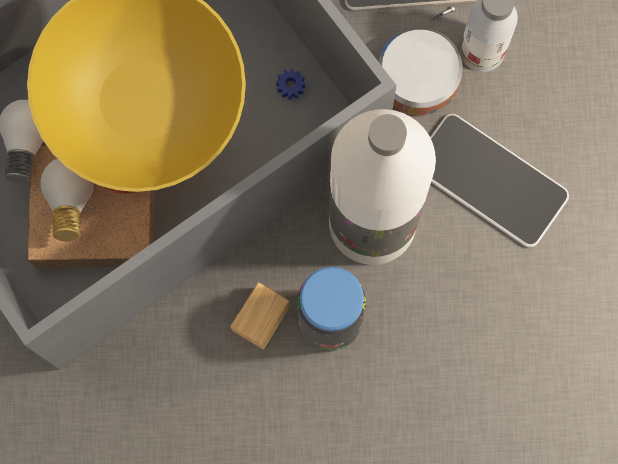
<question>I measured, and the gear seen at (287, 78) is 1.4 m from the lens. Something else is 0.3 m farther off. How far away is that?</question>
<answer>1.7 m</answer>
